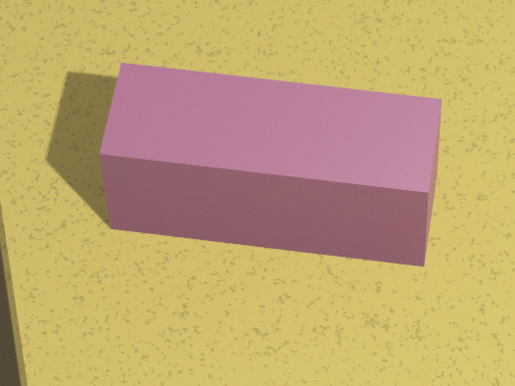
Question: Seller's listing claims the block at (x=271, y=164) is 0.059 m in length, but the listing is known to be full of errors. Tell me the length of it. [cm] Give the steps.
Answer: Distance from the camera ~ 68.6 cm
Endpoints: (101, 145), (435, 183)
Apparent size = sqrt((435 - 101)**2 + (183 - 145)**2) = 336 px
Focal length ~ 2330 px
Actual size = distance from the camera * apparent size / focal length = 68.6 * 336 / 2330 = 9.9 cm
